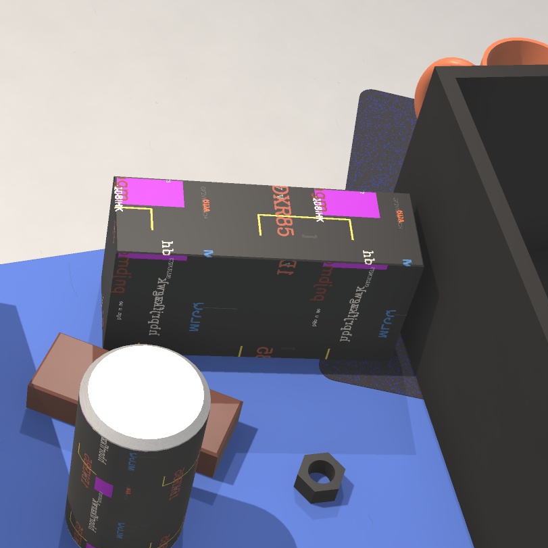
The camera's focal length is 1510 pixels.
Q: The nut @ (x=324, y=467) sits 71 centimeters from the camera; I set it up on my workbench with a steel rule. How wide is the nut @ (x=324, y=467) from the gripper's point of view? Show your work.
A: Distance from the camera: about 71.0 cm (given)
Edges: (298, 470), (340, 484)
Size in pixels = sqrt((340 - 298)^2 + (484 - 470)^2) = 44 px
True size = distance from the camera * size in pixels / focal length = 71.0 * 44 / 1510 = 2.1 cm
